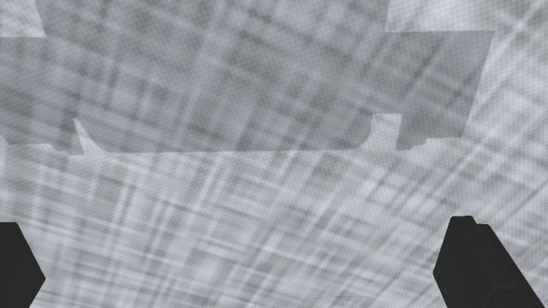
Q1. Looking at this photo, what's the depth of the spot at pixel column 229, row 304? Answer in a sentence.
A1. It's roughly 7.4 inches from the lens.

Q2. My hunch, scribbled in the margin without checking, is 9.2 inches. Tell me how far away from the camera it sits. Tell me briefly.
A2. Looks like 7.4 inches.

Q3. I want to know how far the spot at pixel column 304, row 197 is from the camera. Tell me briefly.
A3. Looks like 5.9 inches.

